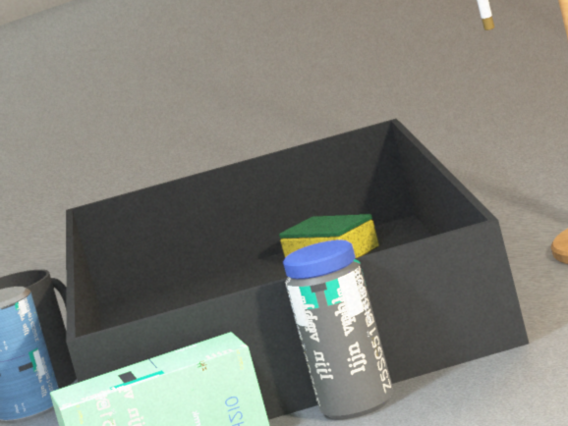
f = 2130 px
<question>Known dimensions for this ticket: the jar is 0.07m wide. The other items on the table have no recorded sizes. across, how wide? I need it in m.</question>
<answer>0.07m</answer>
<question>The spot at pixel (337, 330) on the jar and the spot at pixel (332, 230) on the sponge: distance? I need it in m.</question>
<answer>Straight line: 0.57m.</answer>
